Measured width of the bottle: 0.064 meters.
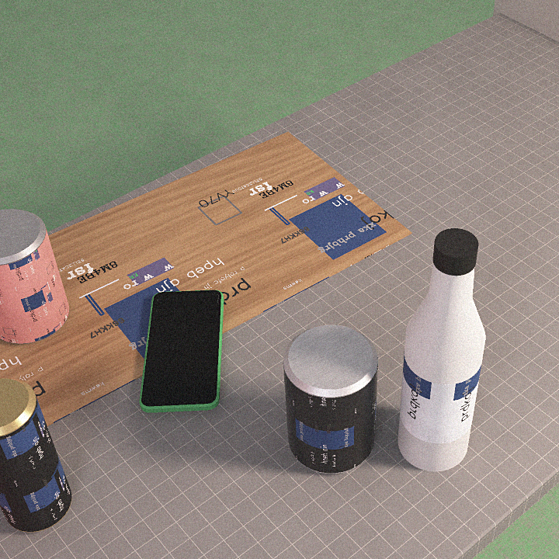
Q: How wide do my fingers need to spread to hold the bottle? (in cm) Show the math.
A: Real size ≈ 6.4 cm (from the question)
Answer: 6.4 cm
